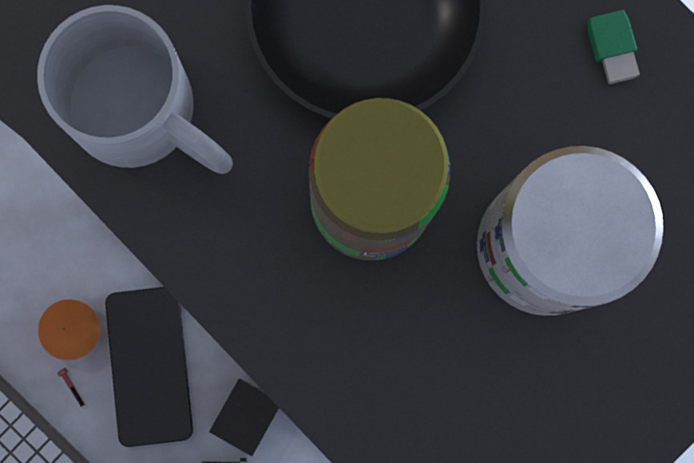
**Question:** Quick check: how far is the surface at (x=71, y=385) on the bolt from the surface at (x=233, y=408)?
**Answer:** 0.172 meters

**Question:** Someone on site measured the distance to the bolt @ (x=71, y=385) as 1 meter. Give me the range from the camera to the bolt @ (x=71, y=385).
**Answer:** 1 meter

